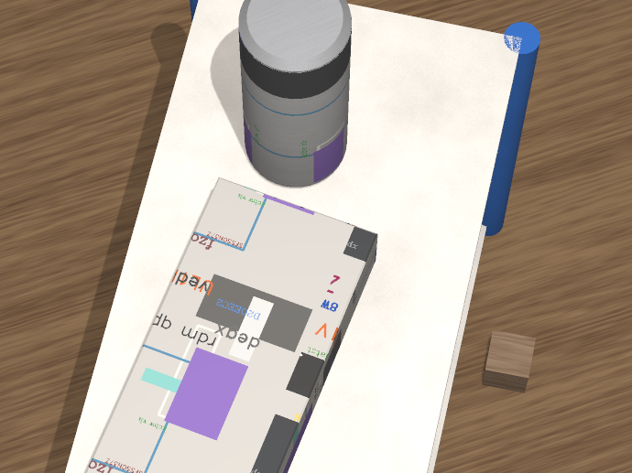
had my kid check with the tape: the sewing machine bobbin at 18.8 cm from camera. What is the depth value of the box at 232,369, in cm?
108.2 cm
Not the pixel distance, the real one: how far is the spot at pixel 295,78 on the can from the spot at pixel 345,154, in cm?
12.8 cm
